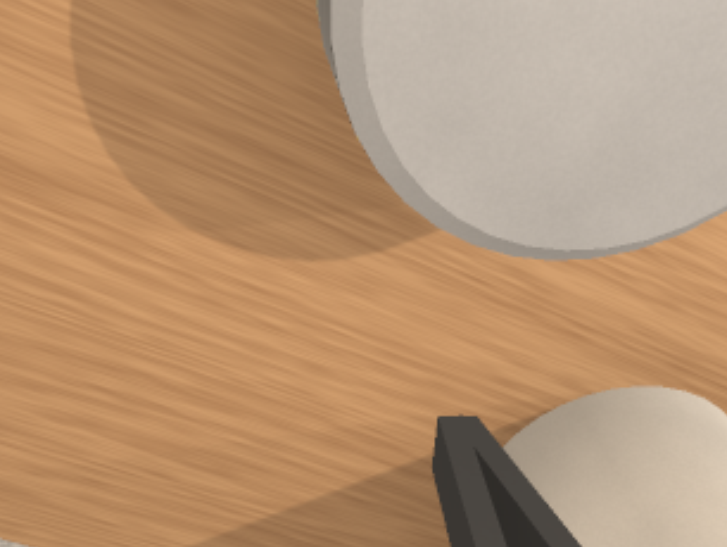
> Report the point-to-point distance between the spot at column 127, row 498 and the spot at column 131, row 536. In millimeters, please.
14 millimeters.
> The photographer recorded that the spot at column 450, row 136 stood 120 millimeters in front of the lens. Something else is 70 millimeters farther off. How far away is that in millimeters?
190 millimeters.
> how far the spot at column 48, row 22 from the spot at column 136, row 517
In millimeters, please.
120 millimeters.
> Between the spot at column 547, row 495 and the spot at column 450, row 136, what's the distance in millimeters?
93 millimeters.
